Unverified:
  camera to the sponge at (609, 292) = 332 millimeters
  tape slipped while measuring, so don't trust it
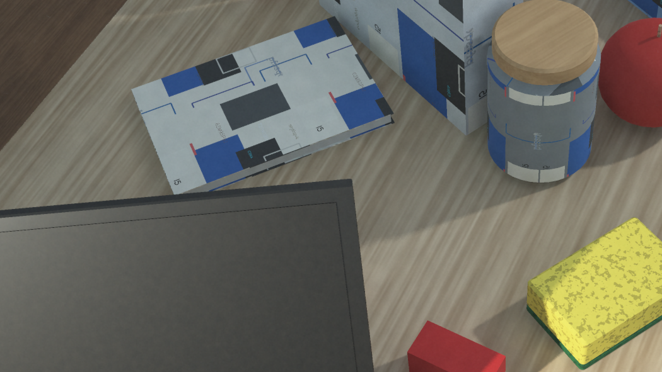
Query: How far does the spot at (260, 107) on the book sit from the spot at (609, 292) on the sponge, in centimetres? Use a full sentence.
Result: The distance from the spot at (609, 292) on the sponge to the spot at (260, 107) on the book is 30.3 cm.
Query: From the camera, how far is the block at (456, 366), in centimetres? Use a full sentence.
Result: In camera coordinates, the block at (456, 366) has a depth of 70.8 cm.
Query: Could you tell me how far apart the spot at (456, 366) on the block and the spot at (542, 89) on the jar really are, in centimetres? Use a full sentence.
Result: Measured in 3D, the distance from the spot at (456, 366) on the block to the spot at (542, 89) on the jar is 18.6 cm.
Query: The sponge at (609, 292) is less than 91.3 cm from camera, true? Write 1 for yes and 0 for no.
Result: 1
